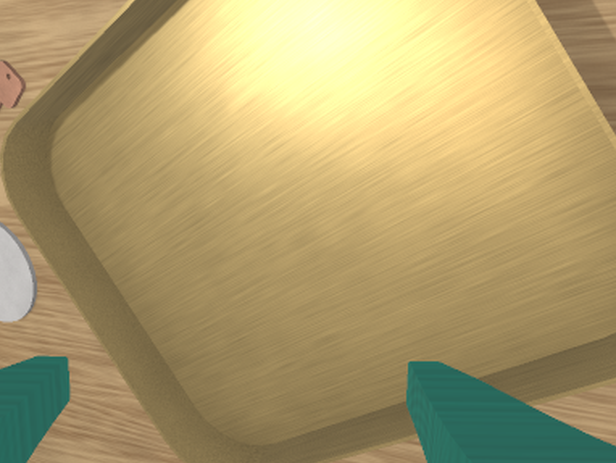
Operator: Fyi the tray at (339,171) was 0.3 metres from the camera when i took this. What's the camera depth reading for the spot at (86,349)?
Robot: 0.429 metres
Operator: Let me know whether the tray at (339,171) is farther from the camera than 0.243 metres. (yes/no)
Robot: yes
